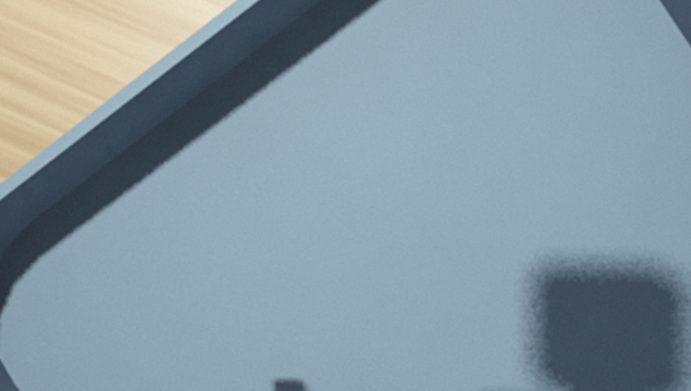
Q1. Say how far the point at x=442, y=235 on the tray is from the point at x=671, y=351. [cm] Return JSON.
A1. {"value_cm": 8}

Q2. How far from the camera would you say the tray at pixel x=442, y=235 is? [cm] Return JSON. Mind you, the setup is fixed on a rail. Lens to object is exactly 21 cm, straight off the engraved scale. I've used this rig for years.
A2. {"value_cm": 21}

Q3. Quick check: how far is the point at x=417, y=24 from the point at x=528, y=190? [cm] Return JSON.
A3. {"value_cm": 6}

